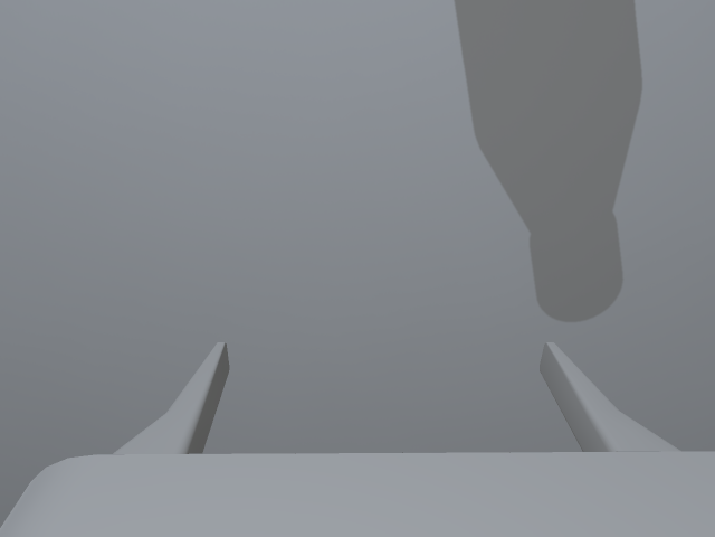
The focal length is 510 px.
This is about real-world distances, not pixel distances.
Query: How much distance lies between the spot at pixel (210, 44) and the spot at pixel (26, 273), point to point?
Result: 154 mm
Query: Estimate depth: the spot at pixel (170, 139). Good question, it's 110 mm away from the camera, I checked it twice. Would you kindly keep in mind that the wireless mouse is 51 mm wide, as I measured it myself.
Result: 110 mm
